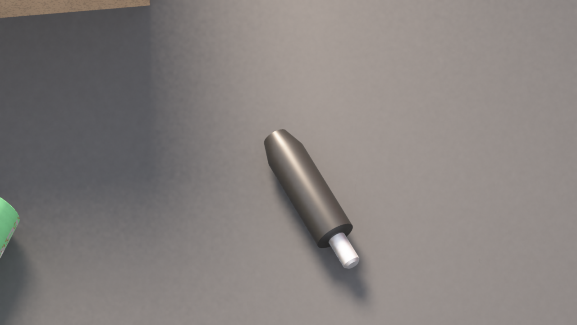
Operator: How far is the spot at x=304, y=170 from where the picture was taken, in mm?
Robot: about 626 mm
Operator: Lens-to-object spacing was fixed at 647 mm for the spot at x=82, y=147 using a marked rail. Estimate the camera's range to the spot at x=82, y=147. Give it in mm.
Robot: 647 mm
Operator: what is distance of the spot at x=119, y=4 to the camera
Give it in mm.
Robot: about 667 mm
